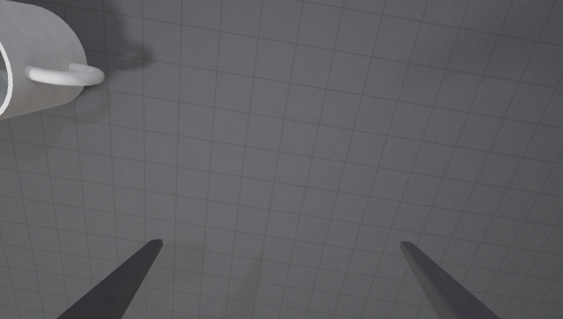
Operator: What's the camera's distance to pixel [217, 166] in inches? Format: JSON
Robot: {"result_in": 11.9}
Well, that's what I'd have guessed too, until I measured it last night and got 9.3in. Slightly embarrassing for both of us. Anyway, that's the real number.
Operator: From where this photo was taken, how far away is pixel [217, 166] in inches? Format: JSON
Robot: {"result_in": 9.3}
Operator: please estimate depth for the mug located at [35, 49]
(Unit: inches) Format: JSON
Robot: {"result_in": 6.6}
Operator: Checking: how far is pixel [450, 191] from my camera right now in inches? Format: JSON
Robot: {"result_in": 9.3}
